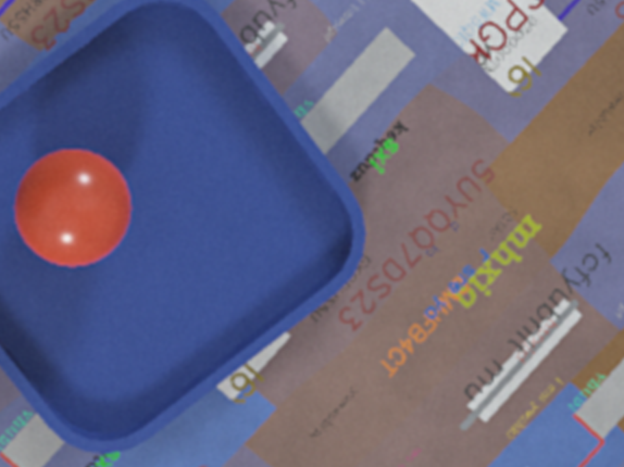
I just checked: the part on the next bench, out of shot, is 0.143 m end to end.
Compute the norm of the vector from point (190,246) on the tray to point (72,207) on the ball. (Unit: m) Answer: 0.089
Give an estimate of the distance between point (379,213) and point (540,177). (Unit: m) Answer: 0.09
